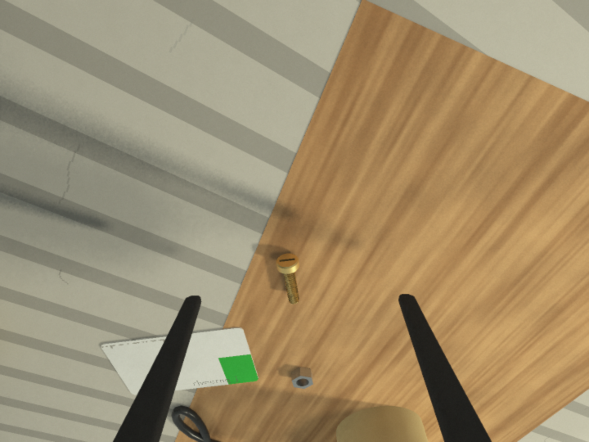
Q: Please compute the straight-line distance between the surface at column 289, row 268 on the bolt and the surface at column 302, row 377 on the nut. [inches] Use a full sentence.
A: The 3D distance between the surface at column 289, row 268 on the bolt and the surface at column 302, row 377 on the nut comes to 3.8 inches.
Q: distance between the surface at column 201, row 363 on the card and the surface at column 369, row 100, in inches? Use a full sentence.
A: Measured point to point, the surface at column 201, row 363 on the card and the surface at column 369, row 100 are 7.4 inches apart.
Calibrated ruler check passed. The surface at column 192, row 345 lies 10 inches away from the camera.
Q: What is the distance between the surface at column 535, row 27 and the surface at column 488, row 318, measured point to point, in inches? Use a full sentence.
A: From the surface at column 535, row 27 to the surface at column 488, row 318 it is 6.7 inches.
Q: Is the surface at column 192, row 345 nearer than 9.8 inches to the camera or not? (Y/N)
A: N
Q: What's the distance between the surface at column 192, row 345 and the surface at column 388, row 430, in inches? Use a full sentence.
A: The segment joining the surface at column 192, row 345 and the surface at column 388, row 430 has a length of 6.1 inches.
